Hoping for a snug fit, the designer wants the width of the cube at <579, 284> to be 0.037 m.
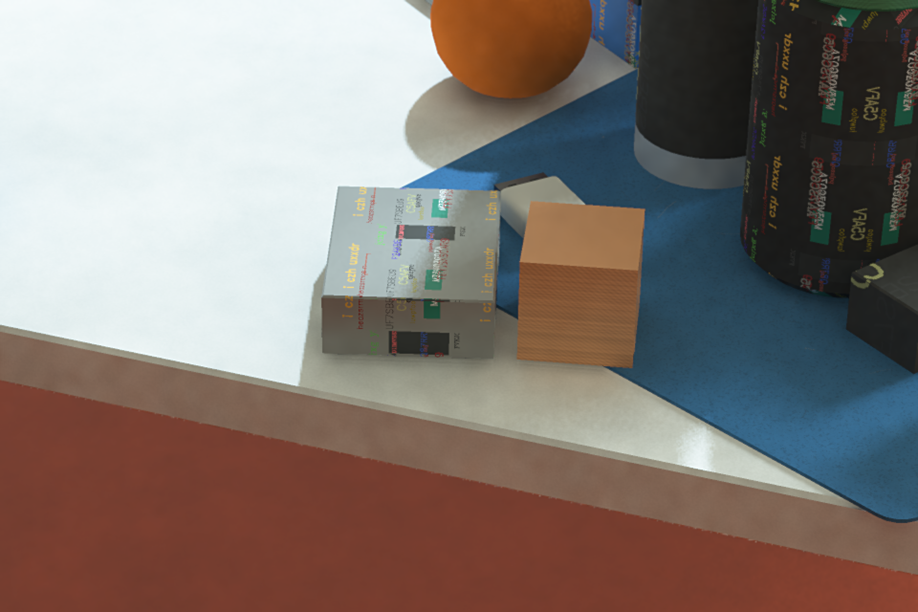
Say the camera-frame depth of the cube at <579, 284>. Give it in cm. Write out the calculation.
Actual size: about 4.7 cm
Opposite edges: (519, 280), (639, 288)
Size in pixels = sqrt((639 - 519)^2 + (288 - 280)^2) = 120 px
Focal length: about 2830 px
Distance from the camera = focal length * actual size / size in pixels = 2830 * 4.7 / 120 = 110.8 cm
